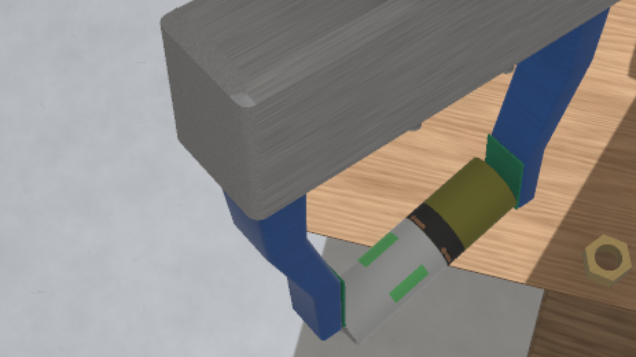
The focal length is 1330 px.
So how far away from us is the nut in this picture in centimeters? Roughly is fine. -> ~81 cm
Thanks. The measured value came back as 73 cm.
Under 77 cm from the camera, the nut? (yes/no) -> yes
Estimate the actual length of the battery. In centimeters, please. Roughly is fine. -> ~6 cm
